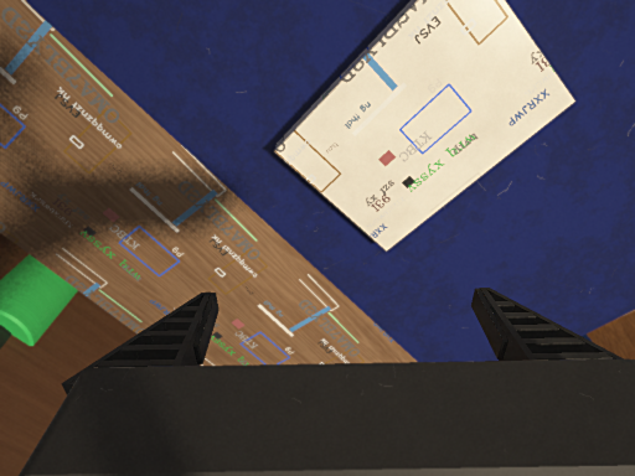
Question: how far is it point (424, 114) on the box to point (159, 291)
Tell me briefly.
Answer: 35 centimetres or so.

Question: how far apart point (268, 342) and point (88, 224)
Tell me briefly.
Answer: I get 25 centimetres.

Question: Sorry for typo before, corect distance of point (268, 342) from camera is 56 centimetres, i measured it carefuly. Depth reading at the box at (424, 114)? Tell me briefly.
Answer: 37 centimetres.

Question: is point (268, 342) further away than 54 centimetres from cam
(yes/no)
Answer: yes

